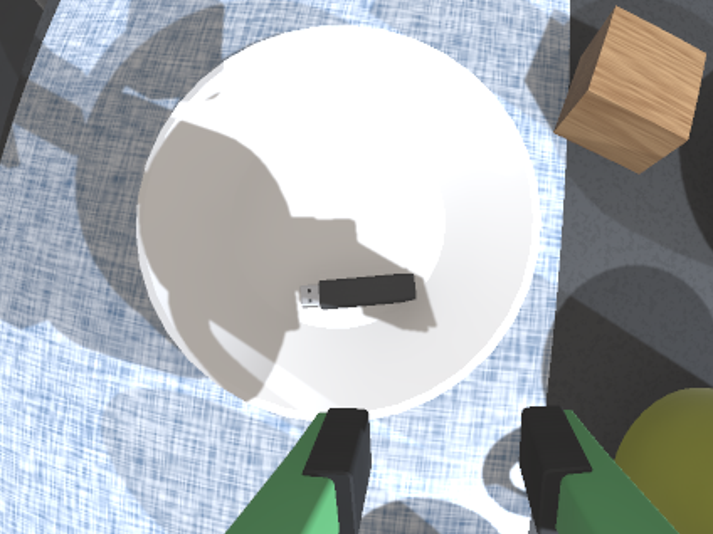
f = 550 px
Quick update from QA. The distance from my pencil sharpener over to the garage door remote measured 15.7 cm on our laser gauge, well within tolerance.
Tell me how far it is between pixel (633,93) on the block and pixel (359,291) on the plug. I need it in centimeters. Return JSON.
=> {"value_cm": 12.3}
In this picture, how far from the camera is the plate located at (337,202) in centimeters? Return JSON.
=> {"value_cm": 21.3}
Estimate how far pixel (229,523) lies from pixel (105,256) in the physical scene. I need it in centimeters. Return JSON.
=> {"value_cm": 11.8}
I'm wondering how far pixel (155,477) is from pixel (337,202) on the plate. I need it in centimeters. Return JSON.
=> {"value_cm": 13.3}
